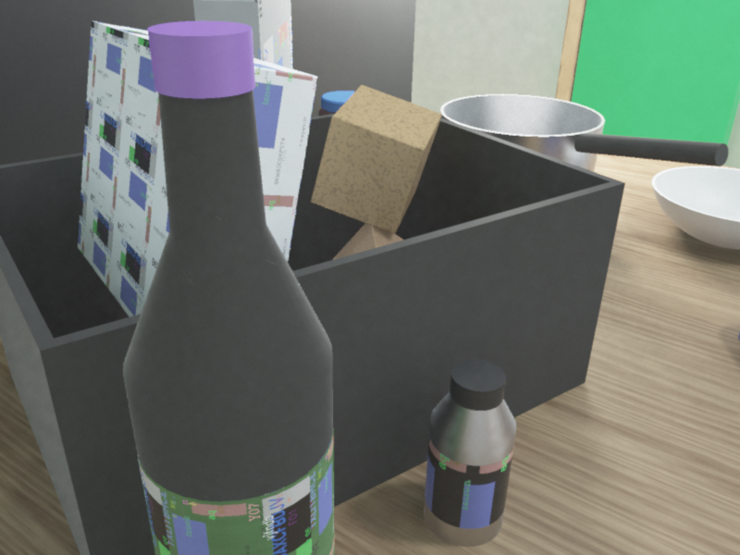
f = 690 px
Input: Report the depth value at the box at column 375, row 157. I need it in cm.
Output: 50.3cm.
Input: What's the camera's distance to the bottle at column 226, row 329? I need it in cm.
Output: 22.1cm.
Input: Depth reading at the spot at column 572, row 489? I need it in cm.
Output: 45.2cm.
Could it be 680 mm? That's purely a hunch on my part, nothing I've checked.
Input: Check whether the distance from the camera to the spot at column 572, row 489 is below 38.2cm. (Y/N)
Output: N.
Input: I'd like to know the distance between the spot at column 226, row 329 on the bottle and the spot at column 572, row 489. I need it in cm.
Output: 31.7cm.
